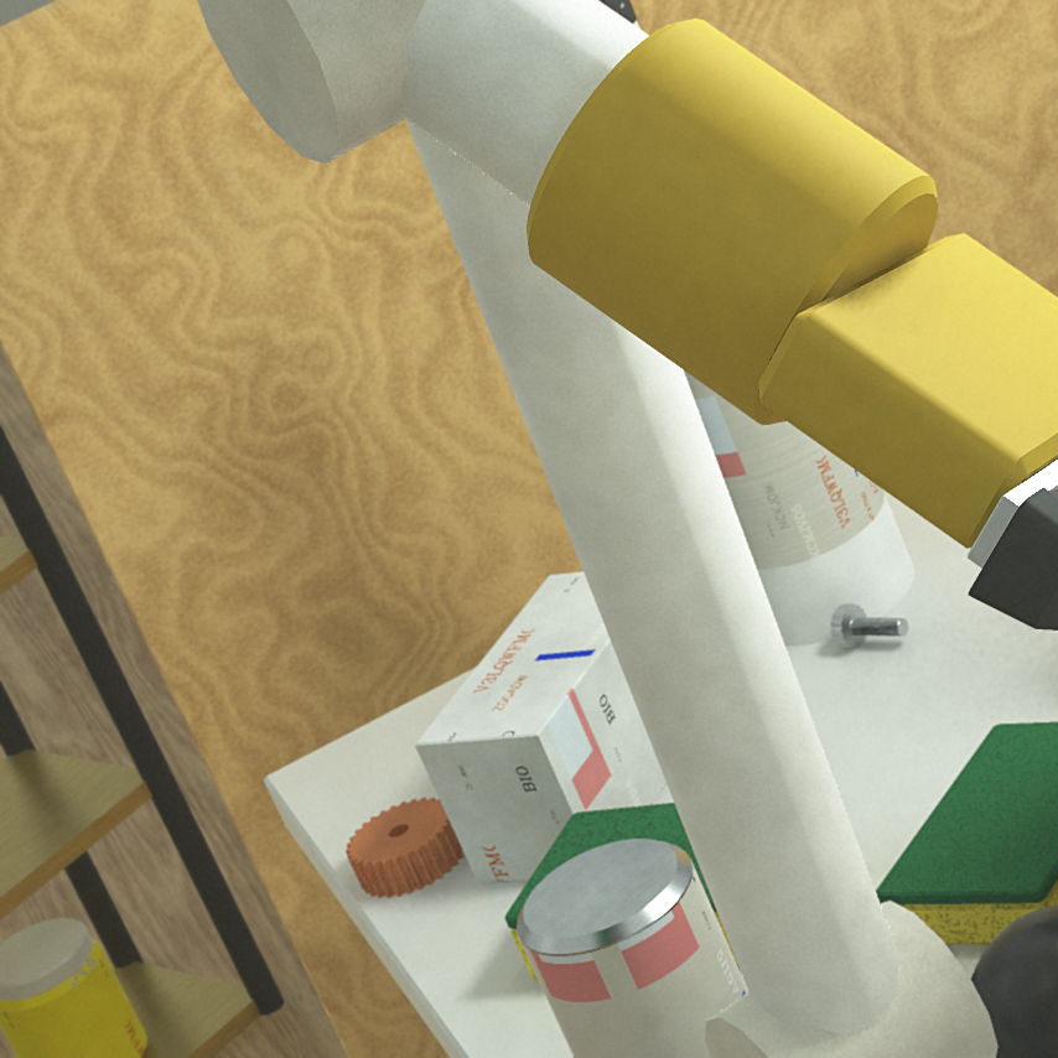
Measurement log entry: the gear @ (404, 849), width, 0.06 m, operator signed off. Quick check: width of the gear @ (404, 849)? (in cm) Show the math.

True span ≈ 6.0 cm (your figure)
There's nothing to calculate: the width is 6.0 cm.
